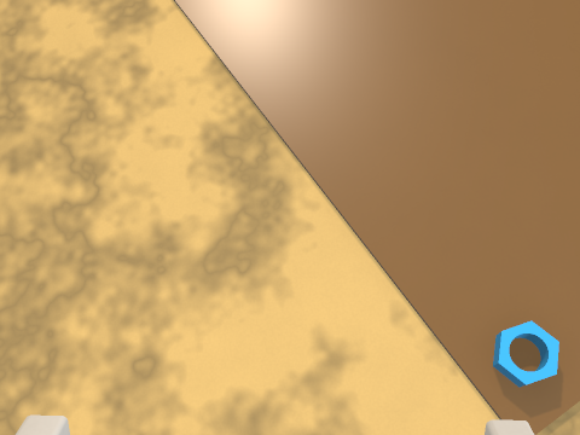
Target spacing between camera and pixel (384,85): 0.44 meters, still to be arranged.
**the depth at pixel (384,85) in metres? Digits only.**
0.221

